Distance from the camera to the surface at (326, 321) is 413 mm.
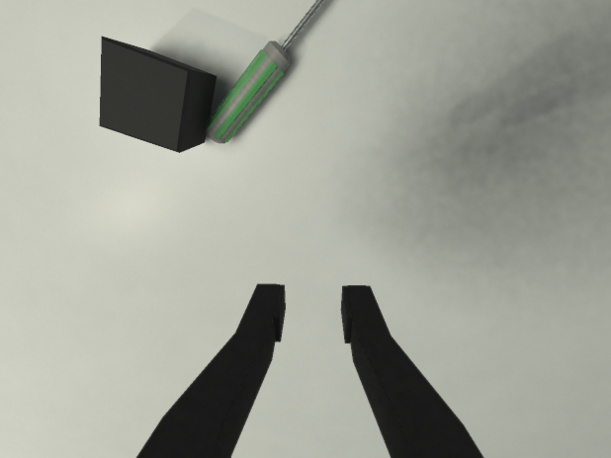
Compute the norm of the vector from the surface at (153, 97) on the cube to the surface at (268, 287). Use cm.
Around 18.9 centimetres.
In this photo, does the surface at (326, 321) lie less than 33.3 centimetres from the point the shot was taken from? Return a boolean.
False
